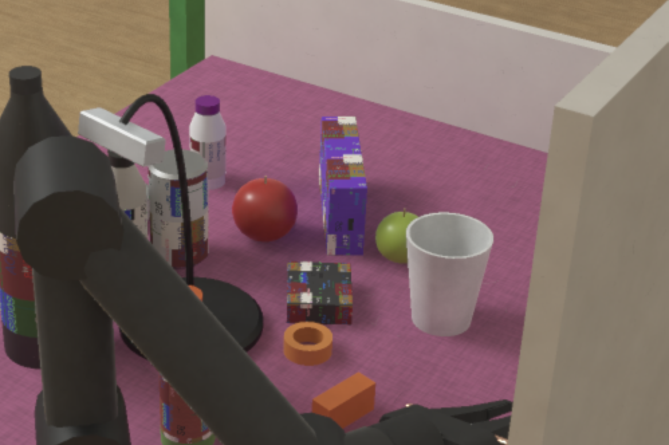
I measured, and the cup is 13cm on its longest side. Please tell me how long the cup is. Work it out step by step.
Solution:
Real size ≈ 13.0 cm (your figure)
No estimate is needed, so the answer is 13.0 cm.
